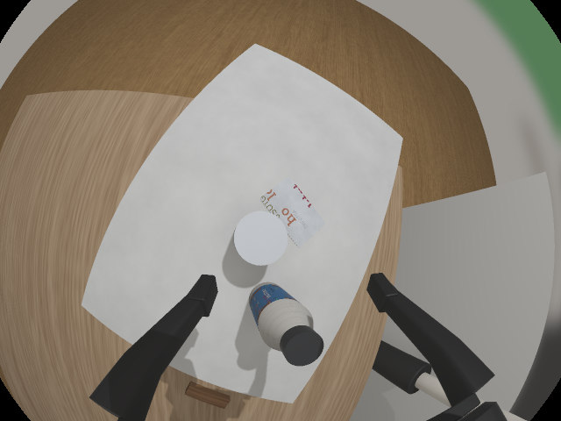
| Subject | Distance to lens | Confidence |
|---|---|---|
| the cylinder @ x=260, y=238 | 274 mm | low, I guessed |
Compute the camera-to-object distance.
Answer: approximately 203 mm
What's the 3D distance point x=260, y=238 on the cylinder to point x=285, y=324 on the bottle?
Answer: approximately 90 mm
